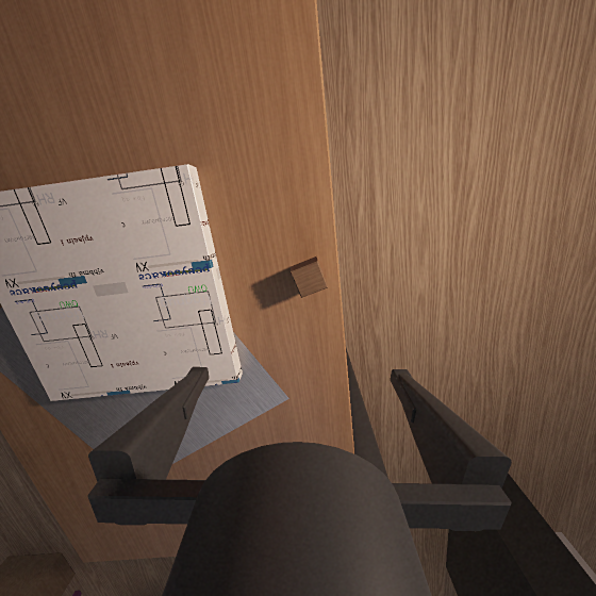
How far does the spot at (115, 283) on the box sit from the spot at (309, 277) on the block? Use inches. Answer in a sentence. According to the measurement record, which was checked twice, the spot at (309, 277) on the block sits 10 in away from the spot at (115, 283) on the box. Measured in 3D, the distance from the spot at (309, 277) on the block to the spot at (115, 283) on the box is 10 in.
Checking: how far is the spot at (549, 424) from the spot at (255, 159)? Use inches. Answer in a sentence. As the crow flies, the spot at (549, 424) to the spot at (255, 159) is 75.3 in.
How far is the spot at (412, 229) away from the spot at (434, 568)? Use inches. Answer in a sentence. The straight-line distance between the spot at (412, 229) and the spot at (434, 568) is 89.5 in.
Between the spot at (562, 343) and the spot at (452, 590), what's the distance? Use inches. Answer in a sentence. Going straight from the spot at (562, 343) to the spot at (452, 590) covers 77 in.
